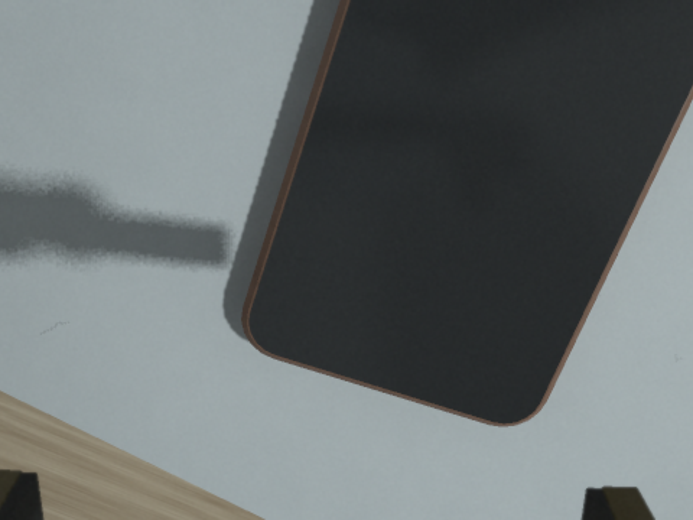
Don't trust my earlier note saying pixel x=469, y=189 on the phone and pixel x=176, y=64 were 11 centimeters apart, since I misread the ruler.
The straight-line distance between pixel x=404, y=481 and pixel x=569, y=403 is 4.7 centimeters.
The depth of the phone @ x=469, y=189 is 18.5 centimeters.
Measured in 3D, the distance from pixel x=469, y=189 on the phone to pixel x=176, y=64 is 6.9 centimeters.
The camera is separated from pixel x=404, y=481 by 22.2 centimeters.
